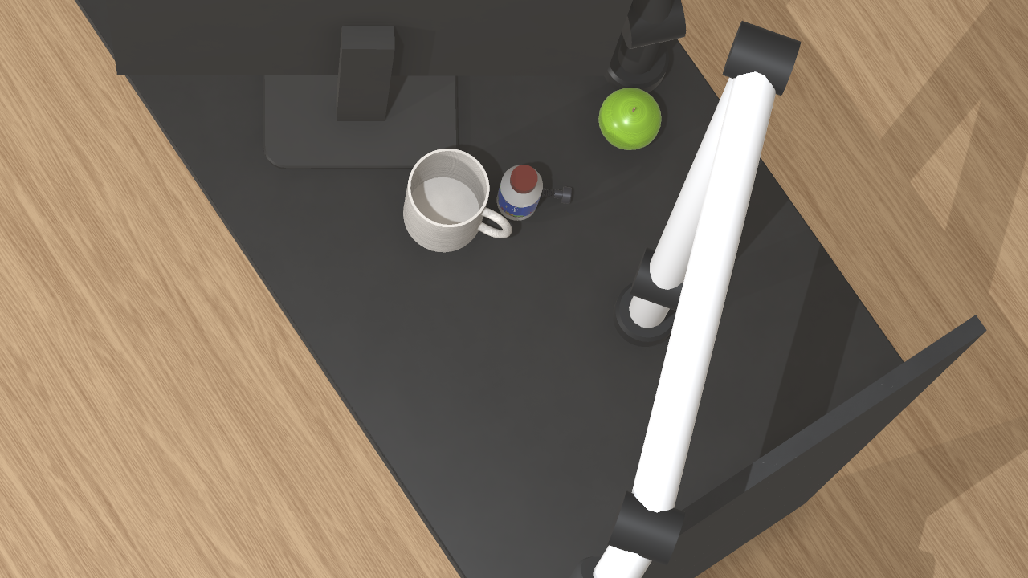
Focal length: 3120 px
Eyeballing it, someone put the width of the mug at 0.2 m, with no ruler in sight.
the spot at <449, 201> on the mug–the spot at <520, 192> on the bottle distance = 0.1 m
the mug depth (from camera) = 3.5 m
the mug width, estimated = 0.1 m
